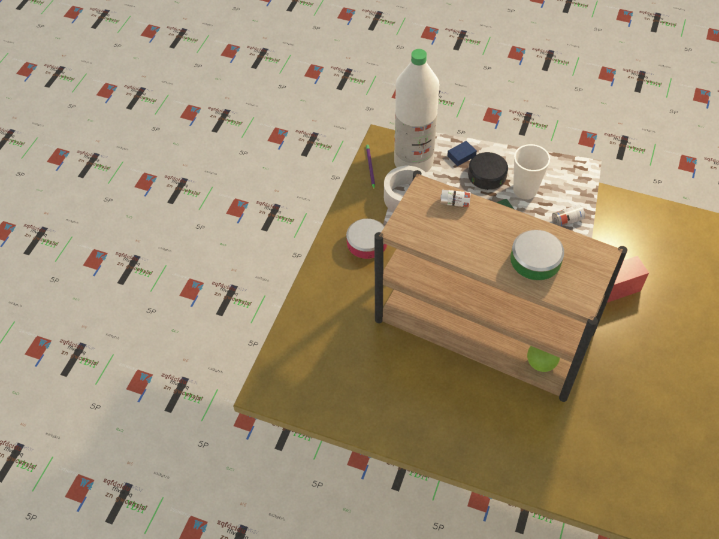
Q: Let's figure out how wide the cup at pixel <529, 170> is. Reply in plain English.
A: The width of the cup at pixel <529, 170> is 0.06 meters.
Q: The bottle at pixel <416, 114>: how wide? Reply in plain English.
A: The bottle at pixel <416, 114> has a width of 0.08 meters.
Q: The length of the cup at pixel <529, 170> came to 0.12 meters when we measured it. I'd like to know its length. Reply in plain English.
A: Along its longest axis, the cup at pixel <529, 170> measures 0.12 meters.
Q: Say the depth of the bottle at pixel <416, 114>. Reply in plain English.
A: The distance between the lens and the bottle at pixel <416, 114> is 1.89 meters.
